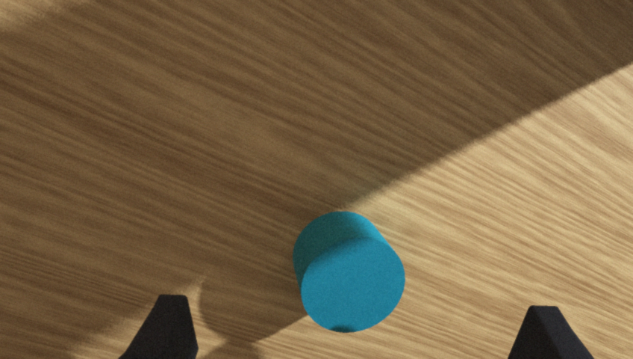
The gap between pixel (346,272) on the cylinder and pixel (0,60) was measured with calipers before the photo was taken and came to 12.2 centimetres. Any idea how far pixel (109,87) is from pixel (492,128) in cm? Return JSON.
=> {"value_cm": 13.4}
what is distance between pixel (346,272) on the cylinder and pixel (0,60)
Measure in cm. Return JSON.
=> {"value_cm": 12.2}
